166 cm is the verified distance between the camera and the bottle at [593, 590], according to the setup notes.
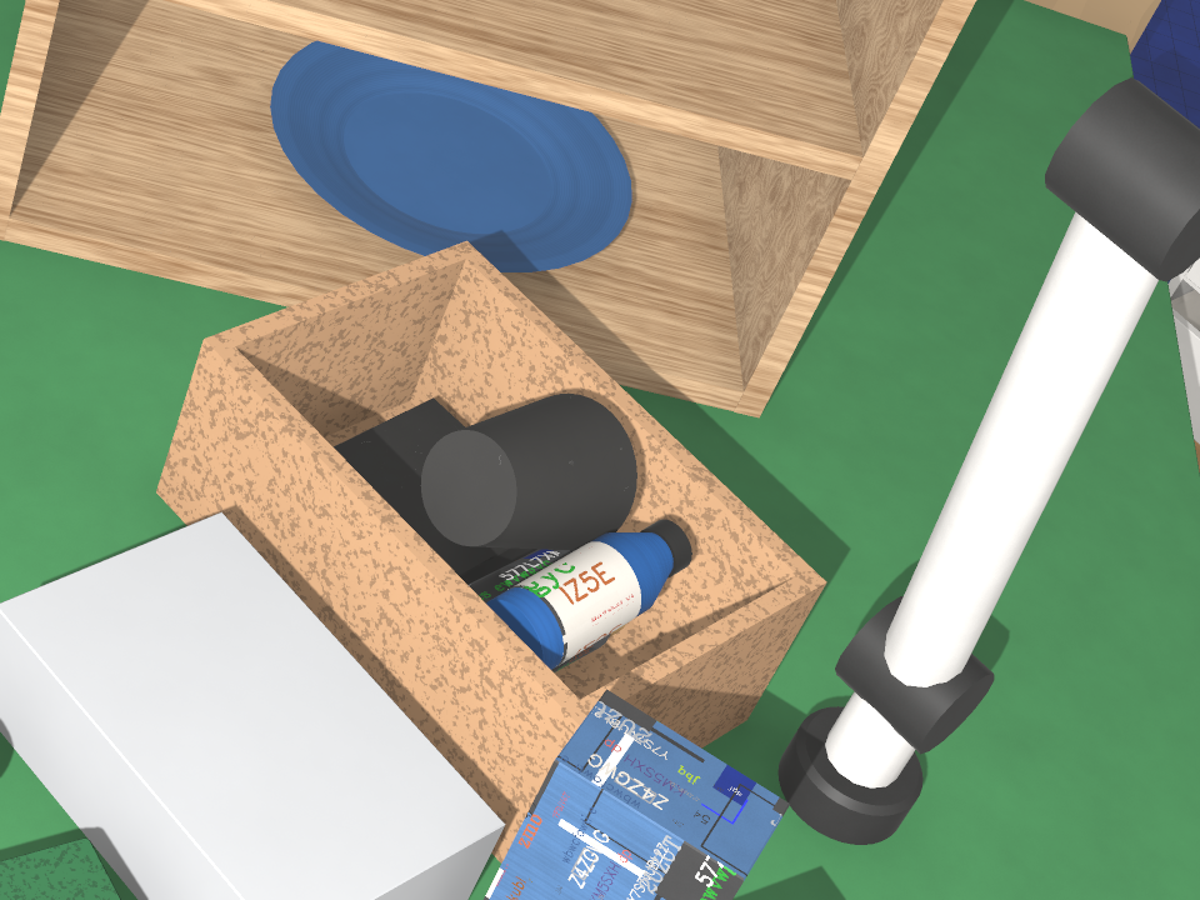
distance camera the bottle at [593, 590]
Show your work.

Depth = 166.0 cm, as given
So the depth is 166.0 cm.
